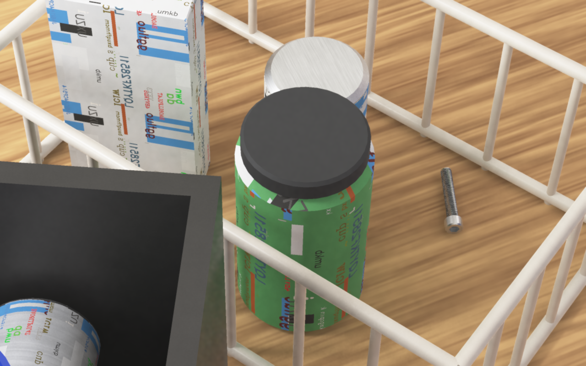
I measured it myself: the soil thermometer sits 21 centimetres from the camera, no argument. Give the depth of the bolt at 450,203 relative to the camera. 100.9 centimetres
